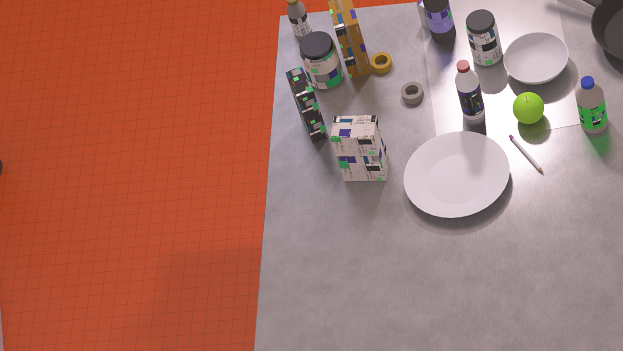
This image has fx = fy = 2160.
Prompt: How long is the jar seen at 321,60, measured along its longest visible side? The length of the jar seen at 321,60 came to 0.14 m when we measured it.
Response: 0.14 m.

